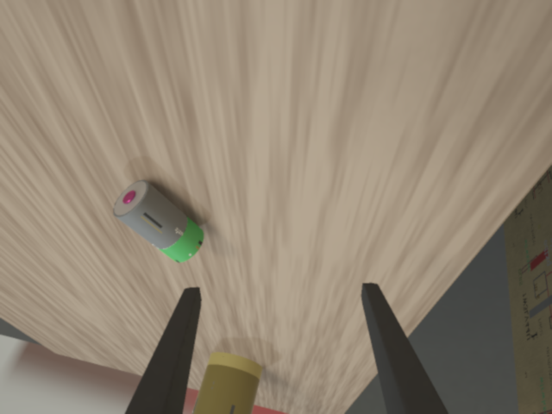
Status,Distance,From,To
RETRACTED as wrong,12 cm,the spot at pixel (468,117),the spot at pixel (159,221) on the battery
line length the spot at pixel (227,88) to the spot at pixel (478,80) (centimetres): 9.2
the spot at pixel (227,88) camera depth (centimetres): 17.1
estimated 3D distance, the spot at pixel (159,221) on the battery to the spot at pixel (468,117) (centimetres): 16.3
